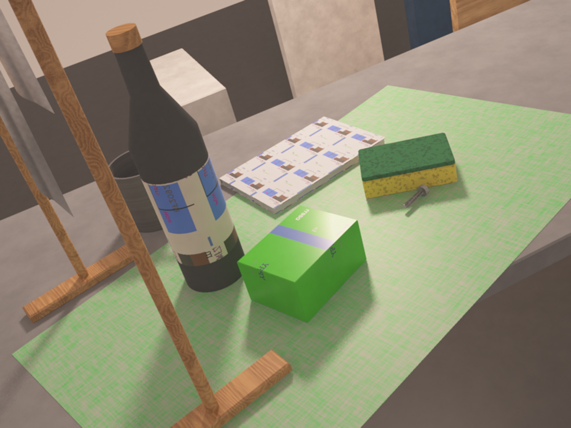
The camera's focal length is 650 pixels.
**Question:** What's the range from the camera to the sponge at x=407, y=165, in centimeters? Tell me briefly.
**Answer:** Roughly 80.3 cm.

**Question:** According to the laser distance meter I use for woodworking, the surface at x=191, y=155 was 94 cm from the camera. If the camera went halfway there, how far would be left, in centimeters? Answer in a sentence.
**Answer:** That would be 47 cm.

